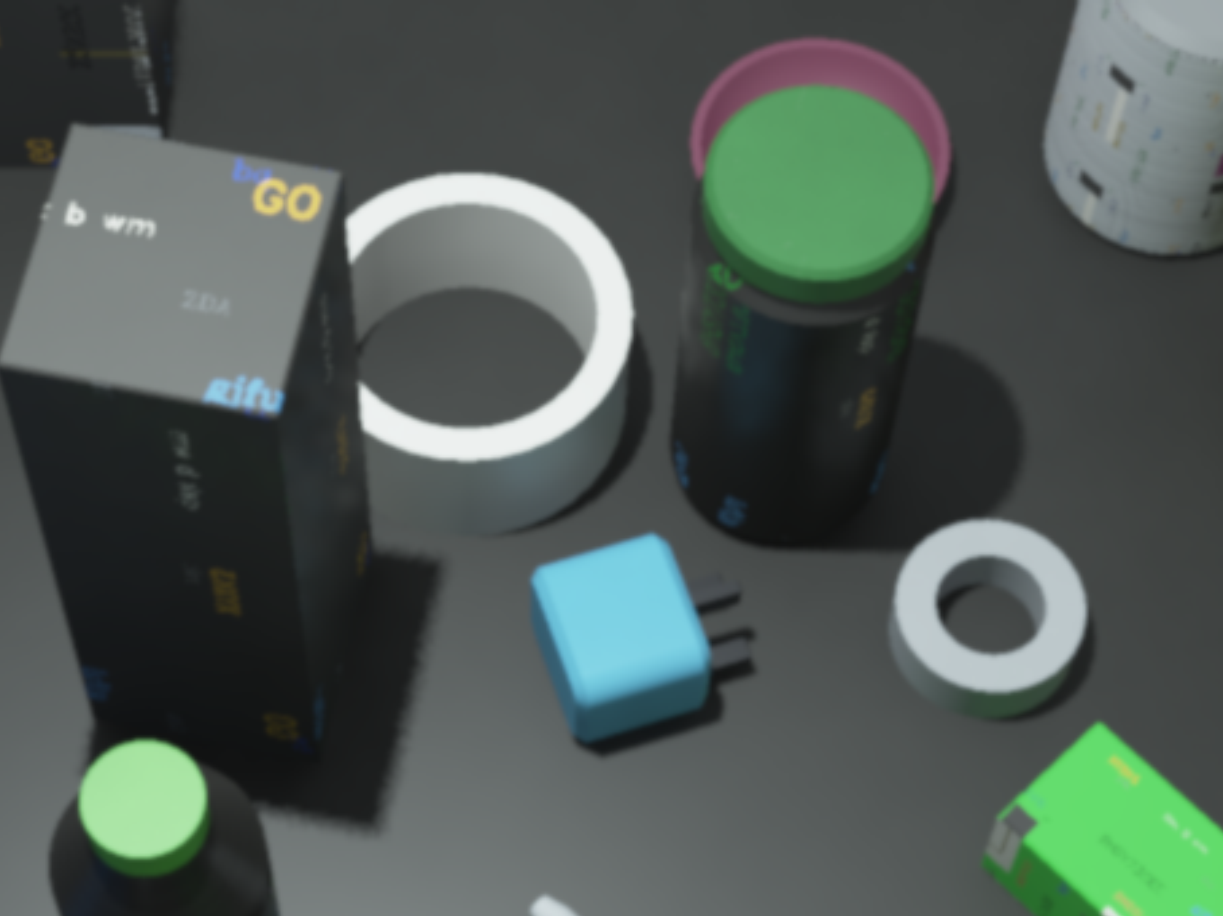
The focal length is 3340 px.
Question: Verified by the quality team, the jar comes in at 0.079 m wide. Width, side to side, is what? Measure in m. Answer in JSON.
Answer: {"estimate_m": 0.079}

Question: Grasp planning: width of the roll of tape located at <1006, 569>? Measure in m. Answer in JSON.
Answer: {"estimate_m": 0.068}

